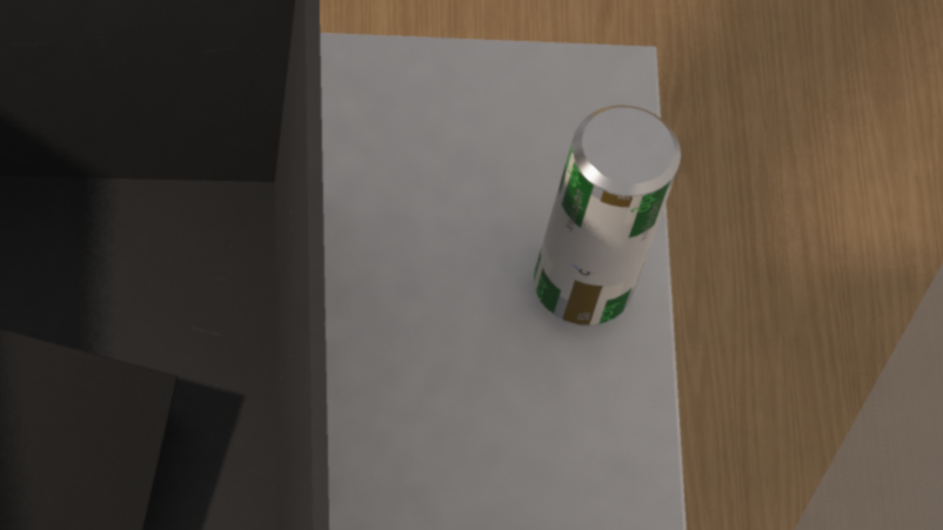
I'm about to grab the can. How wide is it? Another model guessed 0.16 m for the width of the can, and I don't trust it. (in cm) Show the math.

Distance ≈ 128.9 cm
Edge pixels: (555, 199), (654, 232)
Apparent span = √((654 - 555)² + (232 - 199)²) = 104 px
Focal length ≈ 2580 px
True span = distance · apparent span / focal length = 128.9 · 104 / 2580 = 5.2 cm
